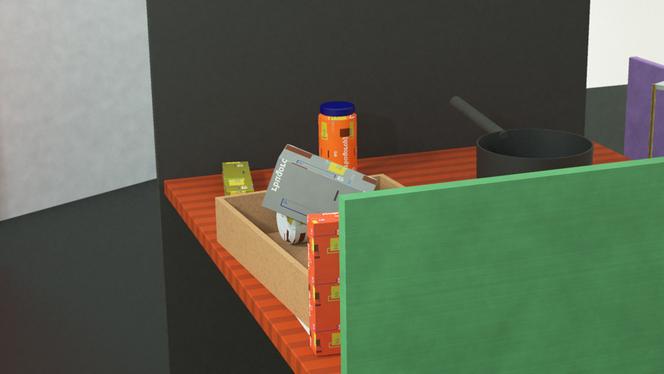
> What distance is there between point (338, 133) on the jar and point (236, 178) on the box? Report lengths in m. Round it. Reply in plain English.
About 0.2 meters apart.
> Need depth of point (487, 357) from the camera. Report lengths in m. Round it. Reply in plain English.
Around 1.4 meters.
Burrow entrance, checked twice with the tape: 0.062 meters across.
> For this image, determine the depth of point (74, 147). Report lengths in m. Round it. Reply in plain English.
Point (74, 147) sits about 5.2 meters away.
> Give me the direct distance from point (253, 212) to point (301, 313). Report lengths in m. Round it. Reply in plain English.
Approximately 0.4 meters.
